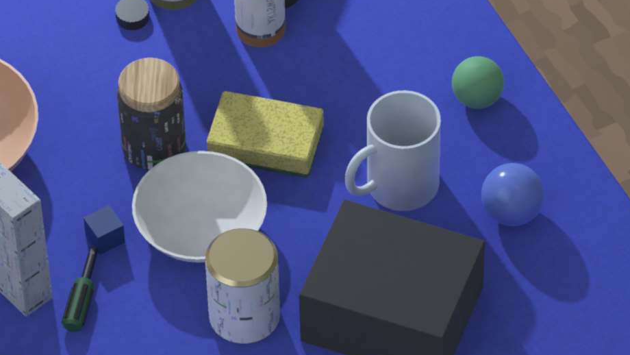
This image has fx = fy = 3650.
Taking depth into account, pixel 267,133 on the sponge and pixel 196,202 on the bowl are 0.11m apart.
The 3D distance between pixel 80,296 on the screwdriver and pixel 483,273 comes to 0.42m.
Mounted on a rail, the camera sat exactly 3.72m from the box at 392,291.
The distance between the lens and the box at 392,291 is 3.72m.
